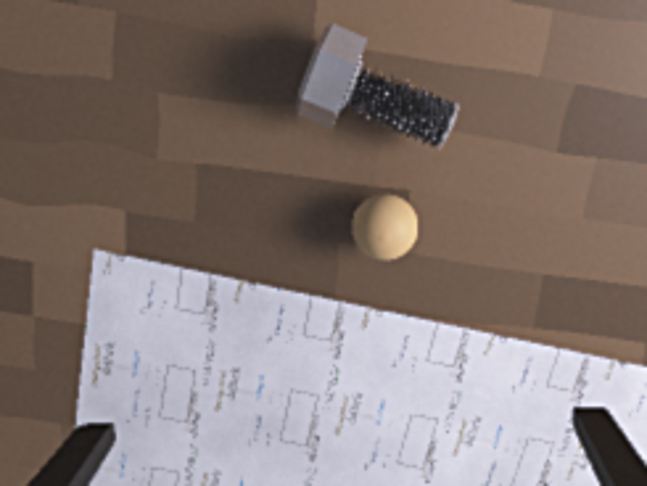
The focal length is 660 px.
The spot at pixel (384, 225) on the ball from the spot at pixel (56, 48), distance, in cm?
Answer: 14.4 cm
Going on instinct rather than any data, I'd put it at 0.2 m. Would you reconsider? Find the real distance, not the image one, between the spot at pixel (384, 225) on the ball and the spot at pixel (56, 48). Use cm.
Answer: 14.4 cm
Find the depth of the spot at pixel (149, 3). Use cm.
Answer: 25.8 cm
